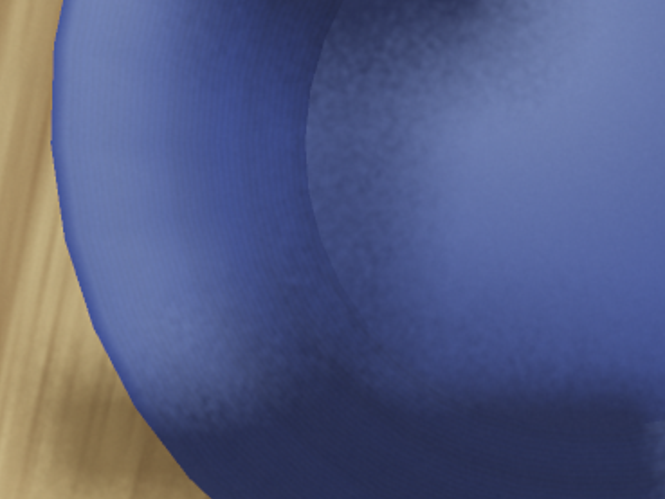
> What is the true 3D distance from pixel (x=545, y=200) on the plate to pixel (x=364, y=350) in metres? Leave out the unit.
0.05
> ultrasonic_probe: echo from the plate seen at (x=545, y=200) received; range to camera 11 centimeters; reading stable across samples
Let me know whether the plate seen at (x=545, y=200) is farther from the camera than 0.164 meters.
No
